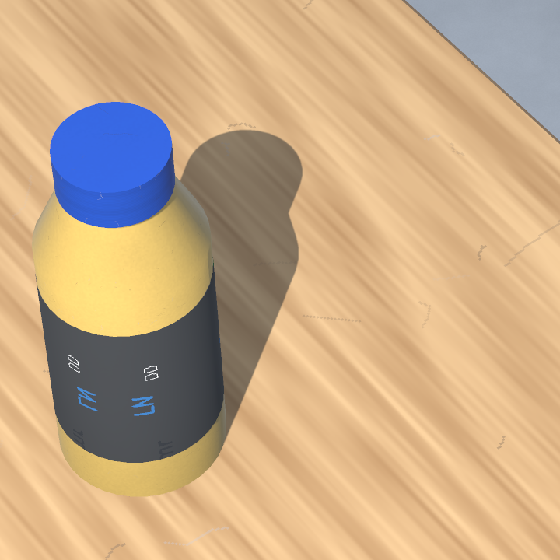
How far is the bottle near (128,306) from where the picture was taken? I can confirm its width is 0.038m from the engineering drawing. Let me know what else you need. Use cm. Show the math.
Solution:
True span ≈ 3.8 cm (from the question)
Opposite edges: (40, 310), (215, 288)
Span in the image = √((215 - 40)² + (310 - 288)²) = 176 px
Focal length ≈ 3550 px
Distance = focal length × true span / span in the image = 3550 × 3.8 / 176 = 76.6 cm
